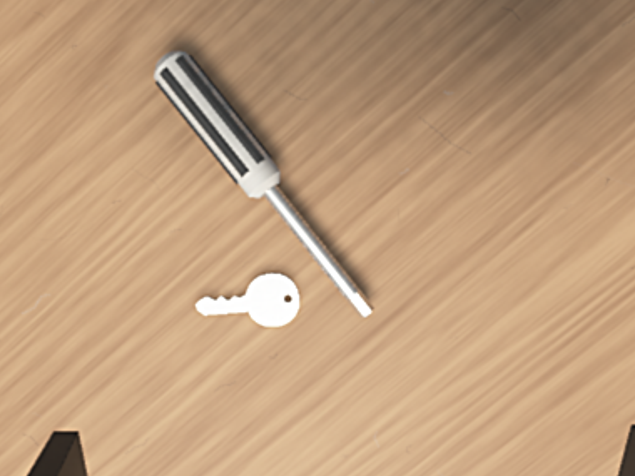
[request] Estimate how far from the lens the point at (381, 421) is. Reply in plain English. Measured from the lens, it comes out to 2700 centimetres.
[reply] About 26 centimetres, going by the photo. Is 2700 centimetres a typo?
